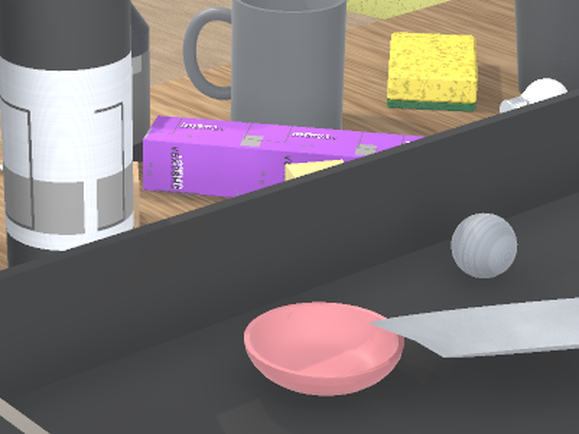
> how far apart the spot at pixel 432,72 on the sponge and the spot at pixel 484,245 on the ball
Around 31.7 cm.
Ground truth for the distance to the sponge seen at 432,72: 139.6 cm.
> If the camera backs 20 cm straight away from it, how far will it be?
That comes to 159.6 cm.
